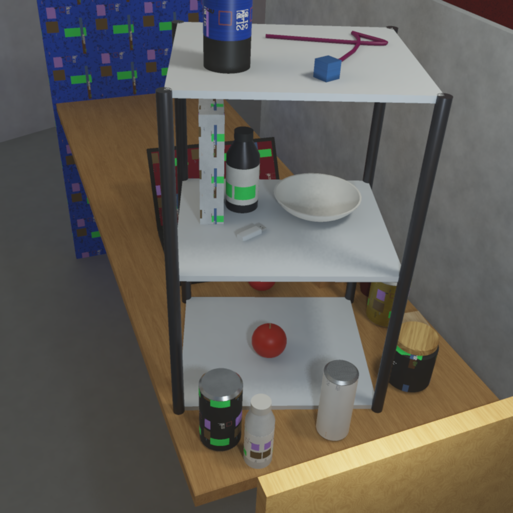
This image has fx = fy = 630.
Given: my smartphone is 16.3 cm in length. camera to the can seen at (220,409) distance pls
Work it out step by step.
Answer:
Real span ≈ 13.2 cm
Opposite edges: (220, 368), (220, 451)
Span in the image = 451 - 368 = 83 px
Distance from the camera = focal length * real span / span in the image = 630 * 13.2 / 83 = 100.2 cm
